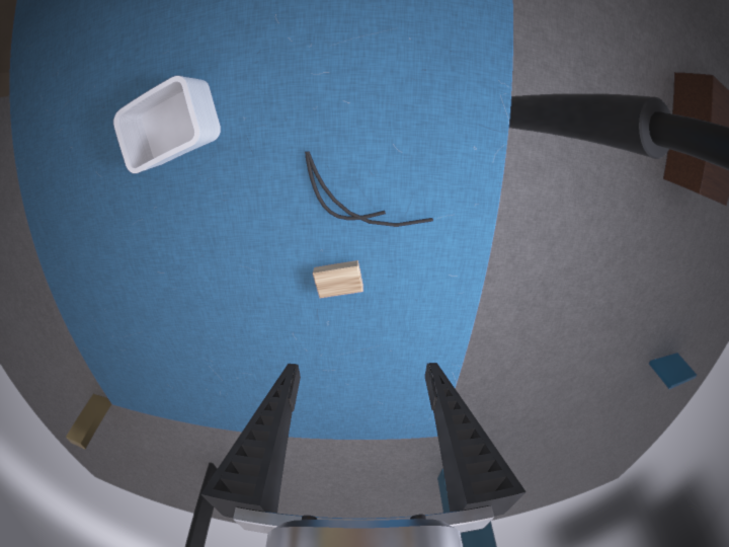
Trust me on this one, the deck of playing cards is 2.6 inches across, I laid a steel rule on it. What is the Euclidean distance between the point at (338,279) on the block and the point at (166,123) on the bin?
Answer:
11 inches
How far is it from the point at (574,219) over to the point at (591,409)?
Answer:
71.3 inches
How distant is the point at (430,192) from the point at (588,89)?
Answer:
47.8 inches
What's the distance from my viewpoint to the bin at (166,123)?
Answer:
10.9 inches
